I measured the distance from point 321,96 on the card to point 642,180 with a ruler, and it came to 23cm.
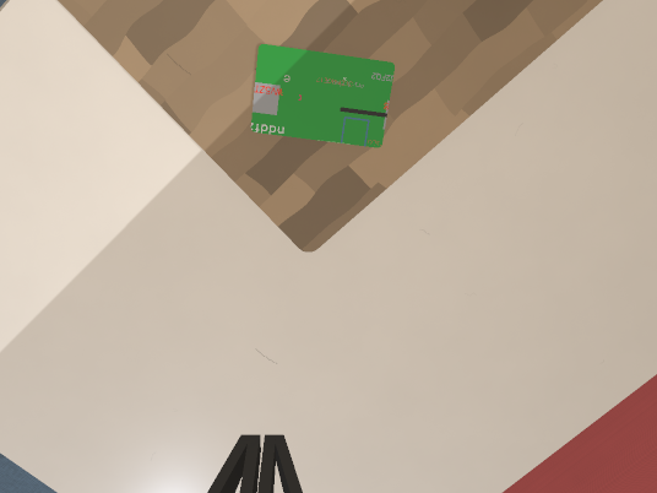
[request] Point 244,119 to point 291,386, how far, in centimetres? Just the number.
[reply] 19.7
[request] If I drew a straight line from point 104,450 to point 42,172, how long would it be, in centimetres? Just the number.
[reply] 21.3
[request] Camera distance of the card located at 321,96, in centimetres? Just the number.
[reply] 38.7
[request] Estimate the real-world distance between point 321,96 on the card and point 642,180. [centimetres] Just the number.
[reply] 23
